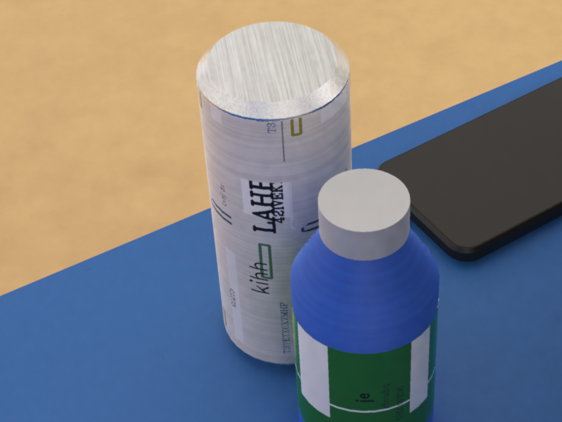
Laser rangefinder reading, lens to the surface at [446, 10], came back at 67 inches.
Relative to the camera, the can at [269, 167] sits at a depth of 18 inches.
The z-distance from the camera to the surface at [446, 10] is 67 inches.
